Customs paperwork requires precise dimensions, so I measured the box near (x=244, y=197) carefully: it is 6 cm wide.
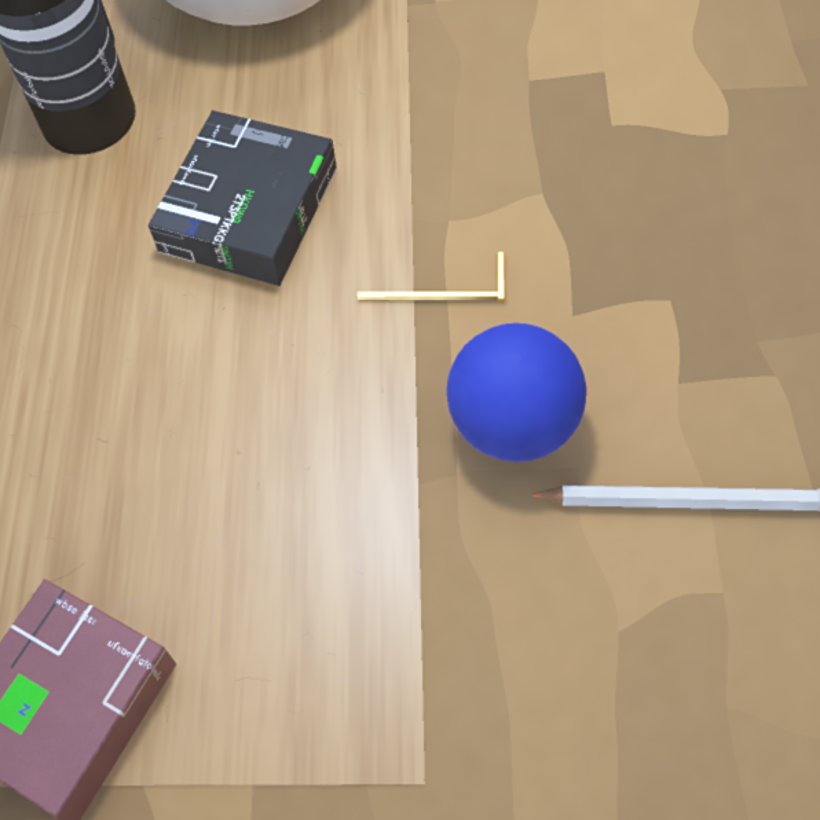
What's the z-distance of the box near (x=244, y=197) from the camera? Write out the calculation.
Physical size ~ 6.0 cm (your figure)
Opposite edges: (182, 165), (308, 226)
Size in the image = sqrt((308 - 182)**2 + (226 - 165)**2) = 140 px
Focal length ~ 1210 px
Distance = focal length * physical size / size in the image = 1210 * 6.0 / 140 = 51.9 cm
